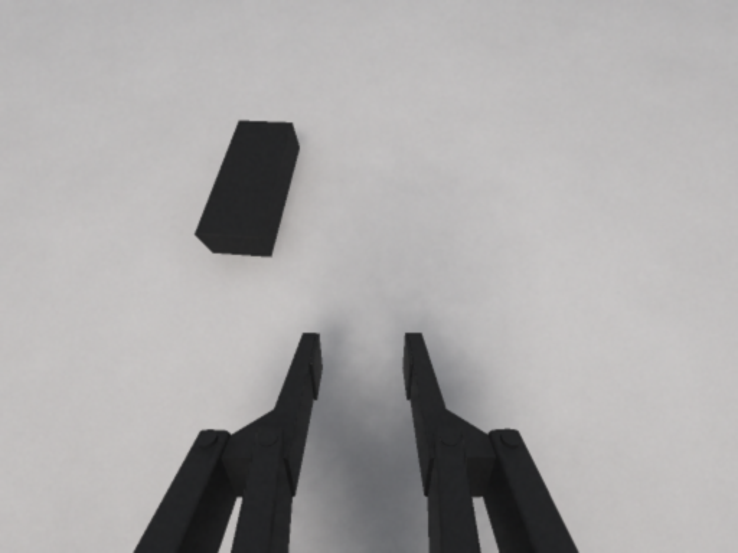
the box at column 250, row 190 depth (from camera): 166 millimetres.
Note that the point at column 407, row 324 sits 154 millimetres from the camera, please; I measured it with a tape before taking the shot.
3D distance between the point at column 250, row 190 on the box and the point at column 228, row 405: 106 millimetres.
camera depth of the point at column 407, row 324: 154 millimetres.
